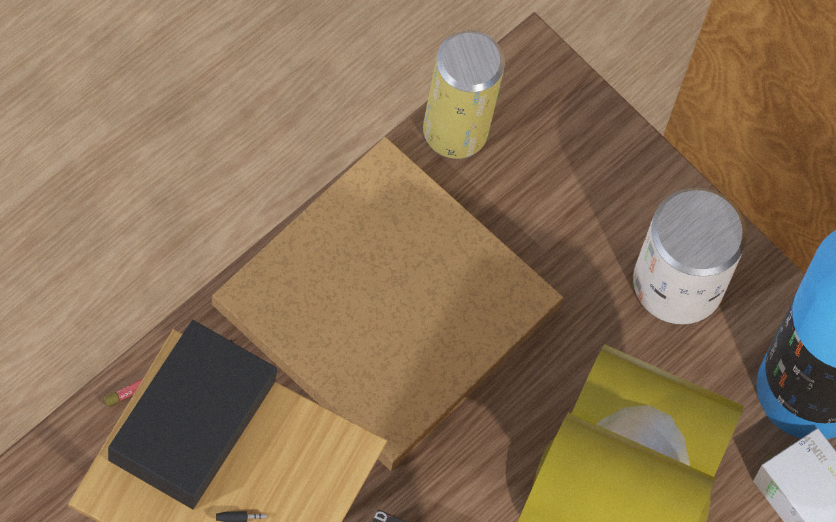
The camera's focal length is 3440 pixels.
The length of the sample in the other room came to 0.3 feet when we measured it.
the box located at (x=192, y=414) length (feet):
0.4
